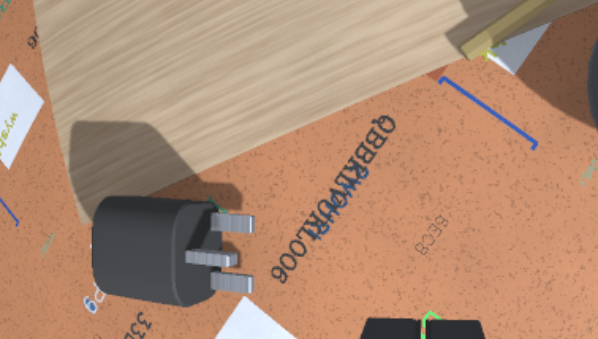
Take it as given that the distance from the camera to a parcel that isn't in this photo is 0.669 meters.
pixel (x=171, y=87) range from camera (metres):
0.233
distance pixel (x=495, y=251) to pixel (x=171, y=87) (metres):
0.141
